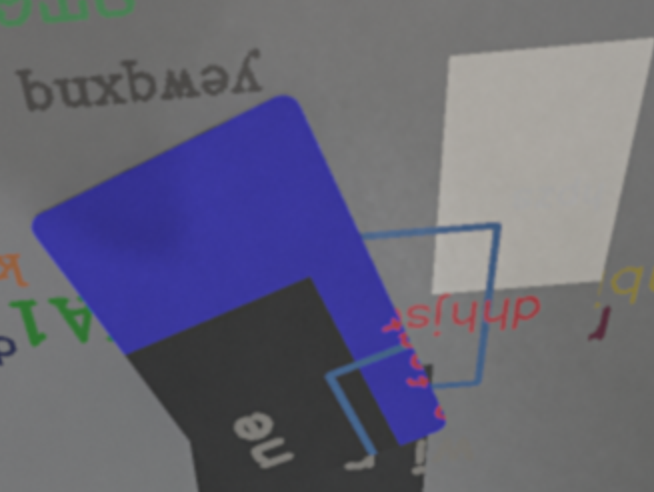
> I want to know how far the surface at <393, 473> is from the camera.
167 mm.
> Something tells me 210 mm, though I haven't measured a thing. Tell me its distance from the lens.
167 mm.
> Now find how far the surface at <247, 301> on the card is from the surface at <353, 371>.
29 mm.
